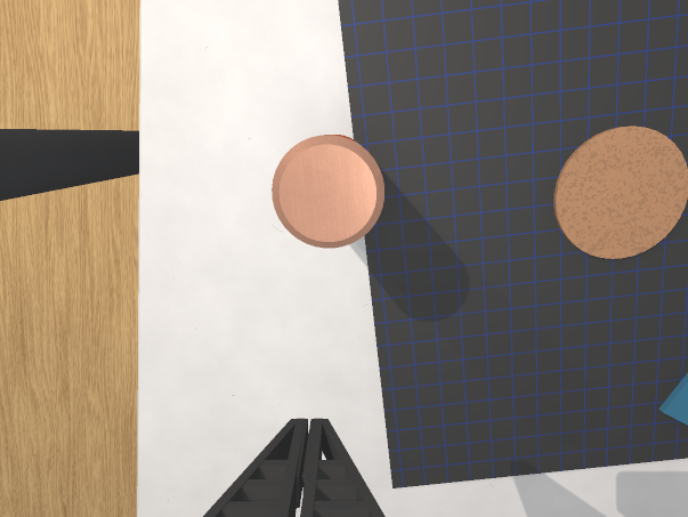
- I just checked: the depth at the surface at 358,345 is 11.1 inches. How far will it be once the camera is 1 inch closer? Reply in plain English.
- It works out to 10.1 inches.
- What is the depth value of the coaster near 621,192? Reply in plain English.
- It's 9.9 inches away.
